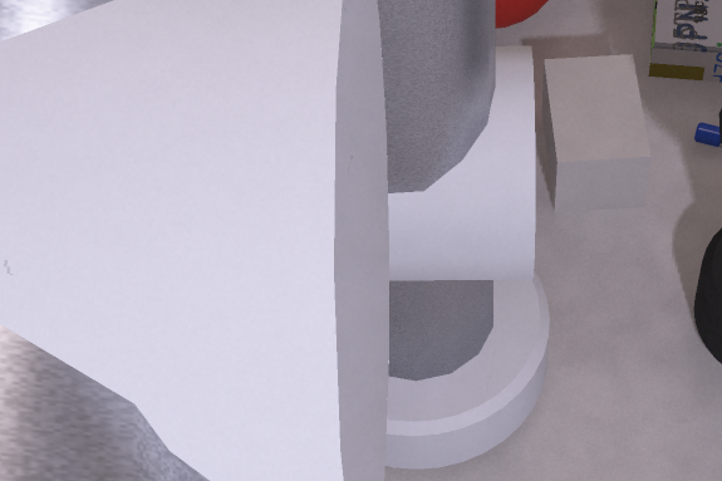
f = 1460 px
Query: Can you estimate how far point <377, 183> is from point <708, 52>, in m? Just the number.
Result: 0.511
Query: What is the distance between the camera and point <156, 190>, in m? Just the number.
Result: 0.142
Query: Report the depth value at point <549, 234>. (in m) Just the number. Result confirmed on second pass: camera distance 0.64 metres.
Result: 0.64
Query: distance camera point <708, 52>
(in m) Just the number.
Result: 0.67
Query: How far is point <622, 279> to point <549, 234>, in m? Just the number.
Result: 0.039
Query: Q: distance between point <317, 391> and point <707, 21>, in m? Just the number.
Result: 0.577
